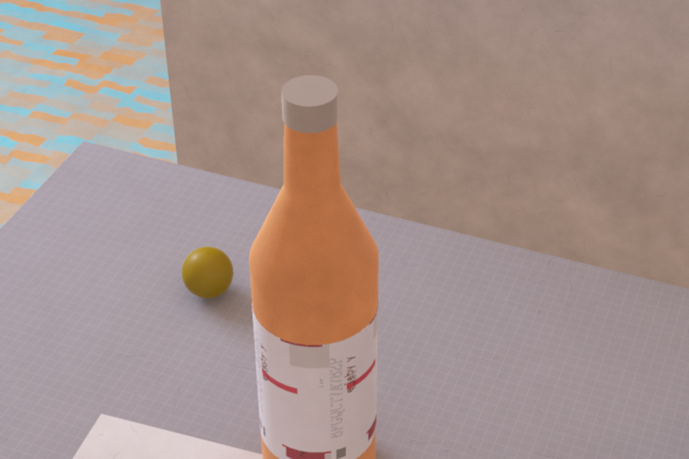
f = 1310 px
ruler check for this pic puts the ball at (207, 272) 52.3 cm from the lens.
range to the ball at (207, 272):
52.3 cm
